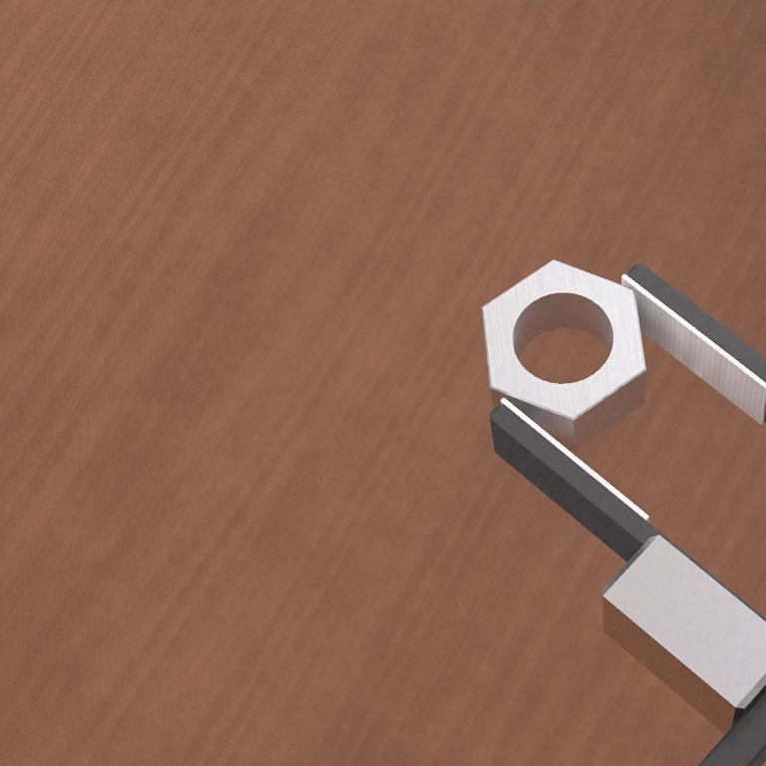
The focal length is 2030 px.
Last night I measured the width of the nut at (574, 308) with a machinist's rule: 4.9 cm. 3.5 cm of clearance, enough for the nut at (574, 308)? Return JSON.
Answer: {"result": false}
